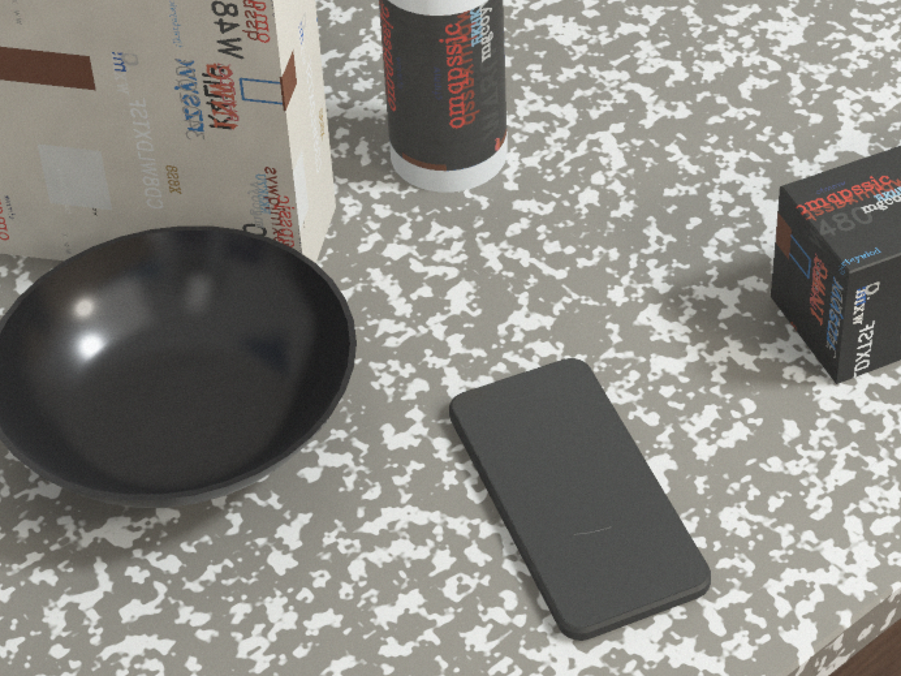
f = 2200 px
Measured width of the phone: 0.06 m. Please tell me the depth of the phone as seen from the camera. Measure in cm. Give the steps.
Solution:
Real span = 6.0 cm (your figure)
Opposite edges: (510, 532), (645, 461)
Apparent span = sqrt((645 - 510)^2 + (532 - 461)^2) = 153 px
Distance = focal length * real span / apparent span = 2200 * 6.0 / 153 = 86.3 cm
